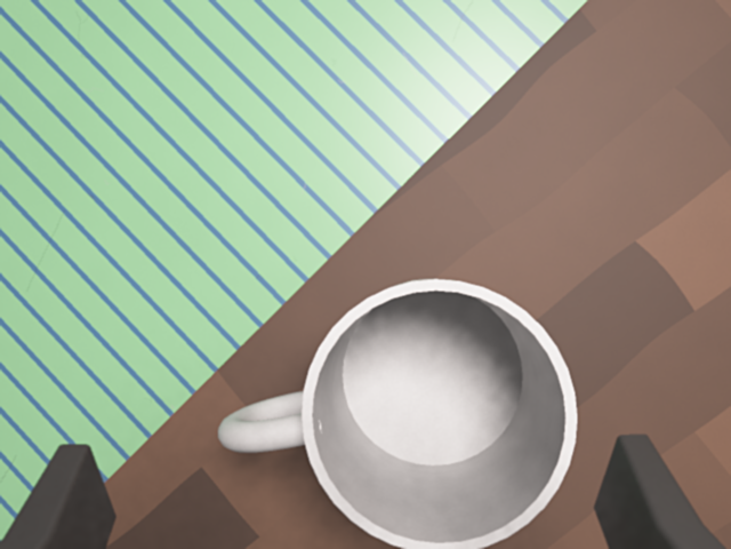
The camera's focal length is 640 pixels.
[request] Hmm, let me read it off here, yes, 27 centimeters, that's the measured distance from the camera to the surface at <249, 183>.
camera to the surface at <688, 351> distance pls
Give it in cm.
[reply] about 25.5 centimeters
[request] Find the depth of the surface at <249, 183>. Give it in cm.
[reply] 27 centimeters
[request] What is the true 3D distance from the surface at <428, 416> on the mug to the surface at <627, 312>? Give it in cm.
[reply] about 9 centimeters
